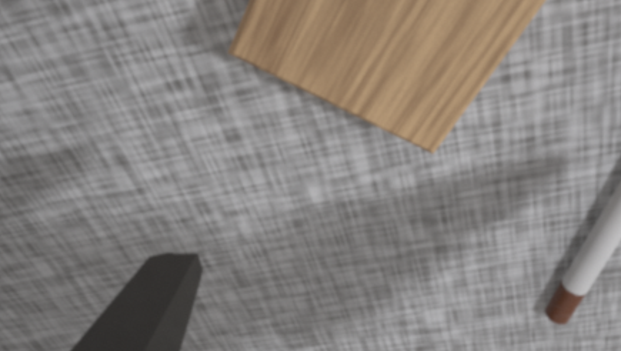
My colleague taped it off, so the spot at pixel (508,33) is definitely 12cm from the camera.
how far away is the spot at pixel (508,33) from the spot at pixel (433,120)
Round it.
3cm
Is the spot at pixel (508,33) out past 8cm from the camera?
Yes
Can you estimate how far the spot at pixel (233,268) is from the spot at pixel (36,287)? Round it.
8cm
